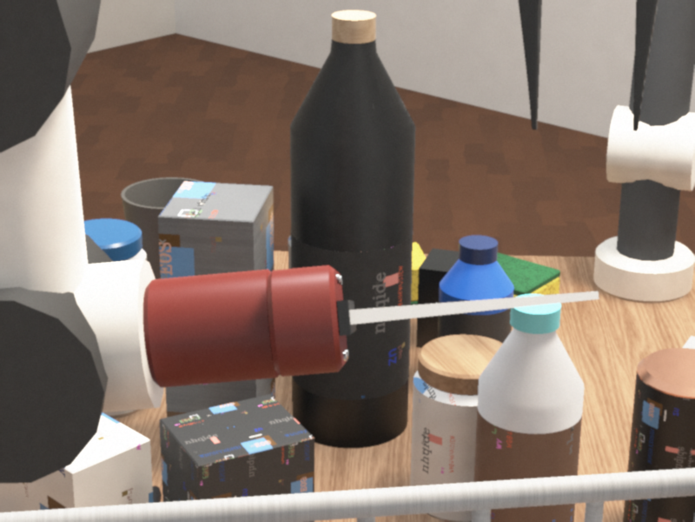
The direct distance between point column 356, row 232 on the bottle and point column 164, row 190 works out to 13.2 inches.
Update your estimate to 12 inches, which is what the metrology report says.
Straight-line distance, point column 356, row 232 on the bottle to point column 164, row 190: 12 inches.
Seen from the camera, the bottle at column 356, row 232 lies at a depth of 36.1 inches.
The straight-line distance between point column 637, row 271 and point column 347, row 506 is 26.9 inches.
